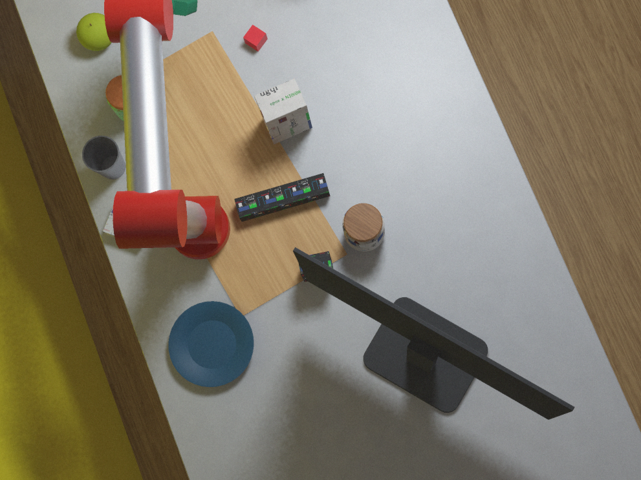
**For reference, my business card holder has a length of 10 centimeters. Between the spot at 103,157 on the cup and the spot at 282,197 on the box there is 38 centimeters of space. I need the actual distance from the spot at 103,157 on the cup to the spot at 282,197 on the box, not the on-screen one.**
38 centimeters.

